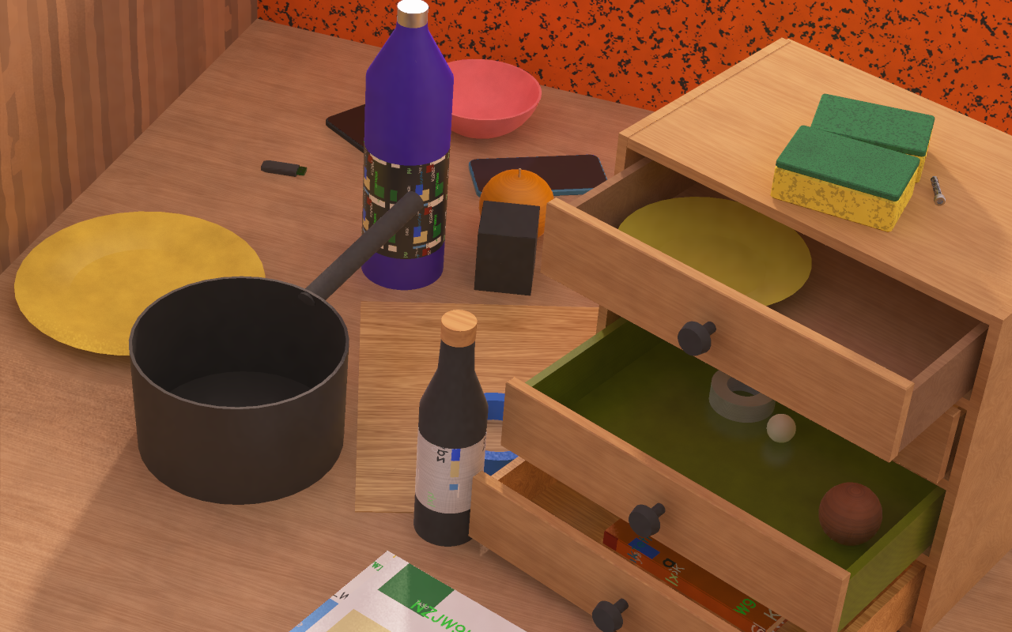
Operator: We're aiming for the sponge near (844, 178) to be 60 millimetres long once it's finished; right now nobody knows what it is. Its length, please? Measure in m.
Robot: 0.11 m
